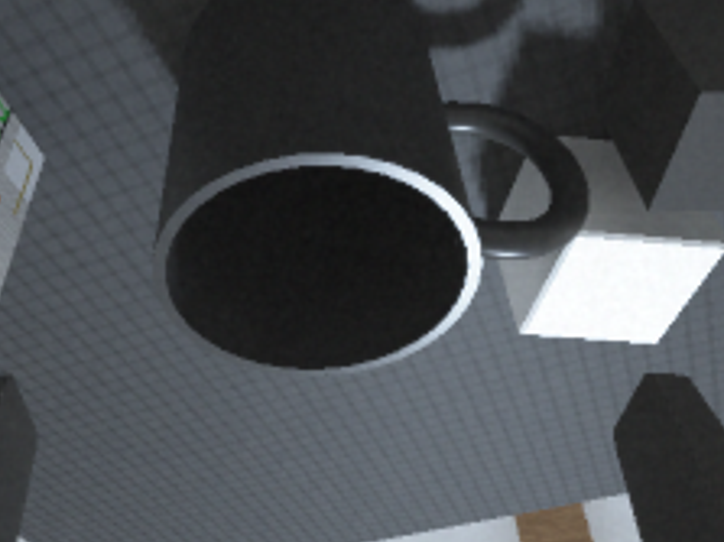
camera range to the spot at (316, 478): 43.5 cm
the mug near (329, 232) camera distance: 24.6 cm
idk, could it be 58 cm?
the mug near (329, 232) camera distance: 24.6 cm
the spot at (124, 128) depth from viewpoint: 25.2 cm
